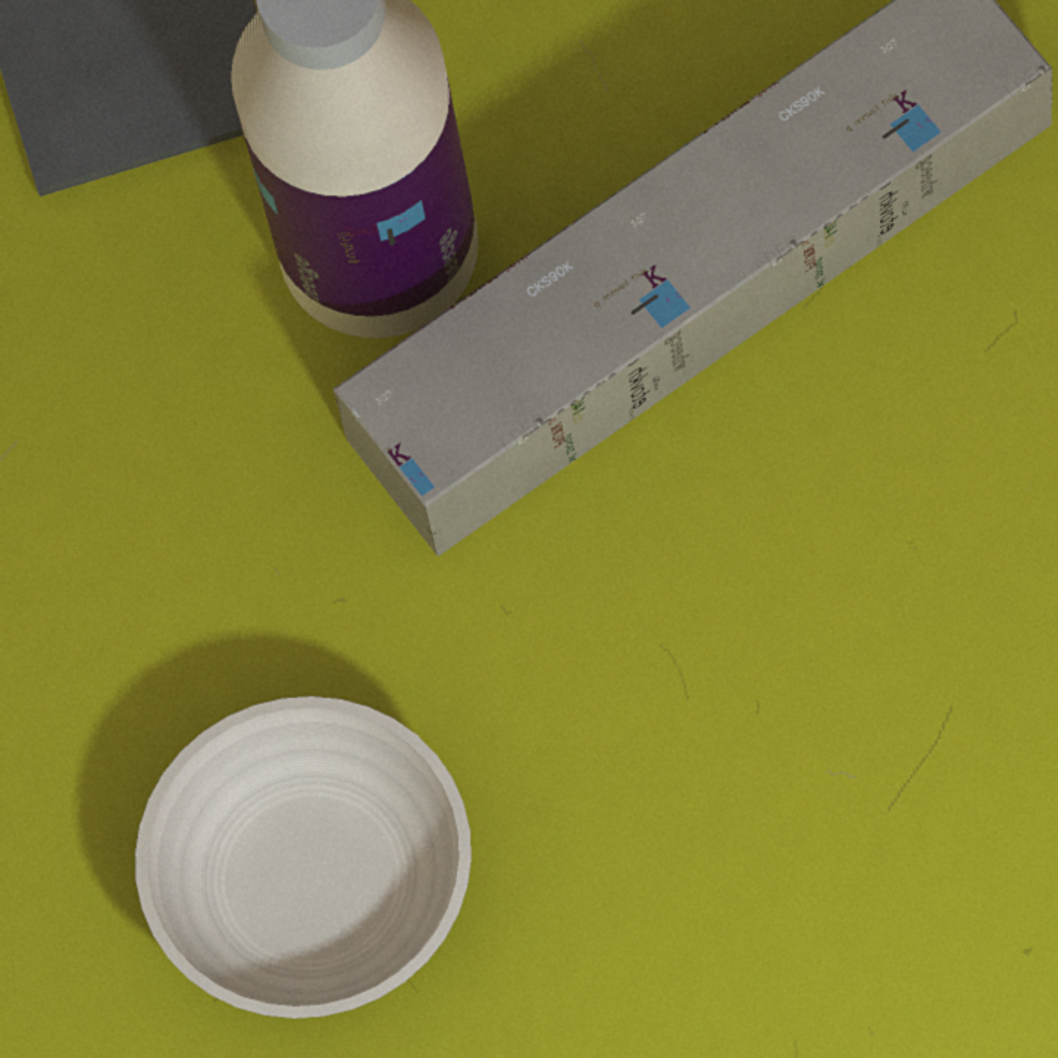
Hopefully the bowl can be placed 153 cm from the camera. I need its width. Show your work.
Depth ≈ 162.6 cm
Edges: (185, 974), (420, 740)
Span in the image = √((420 - 185)² + (974 - 740)²) = 332 px
Focal length ≈ 6500 px
Actual span = depth · span in the image / focal length = 162.6 · 332 / 6500 = 8.3 cm
